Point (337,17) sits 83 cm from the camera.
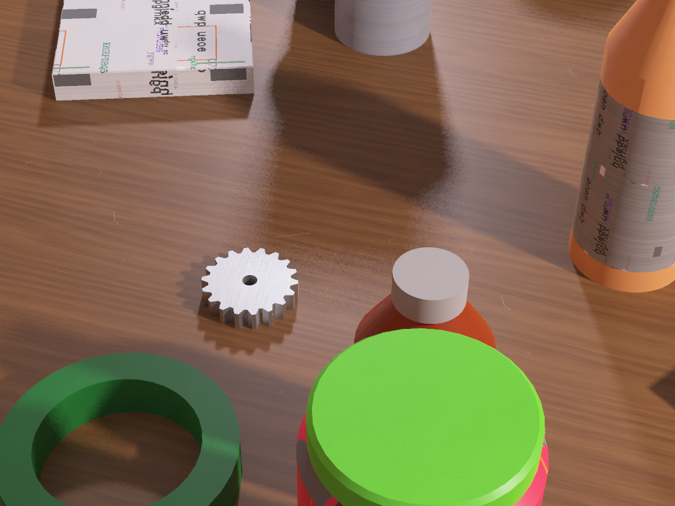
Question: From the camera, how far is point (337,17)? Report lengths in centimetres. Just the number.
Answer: 83

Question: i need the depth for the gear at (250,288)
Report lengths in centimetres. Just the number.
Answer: 64.4

